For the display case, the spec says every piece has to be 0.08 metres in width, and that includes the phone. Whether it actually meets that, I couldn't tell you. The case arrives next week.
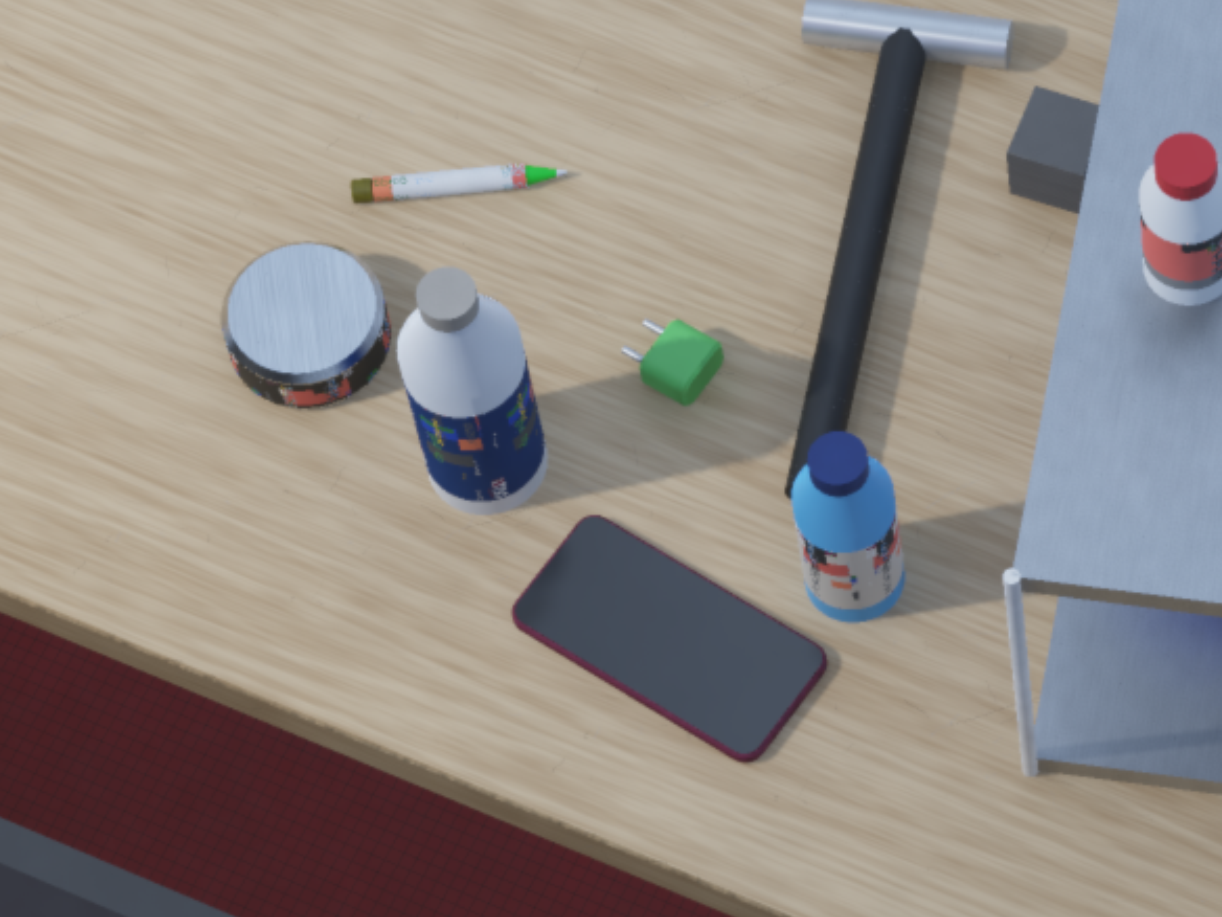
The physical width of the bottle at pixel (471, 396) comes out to 0.06 metres.
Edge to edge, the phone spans 0.07 metres.
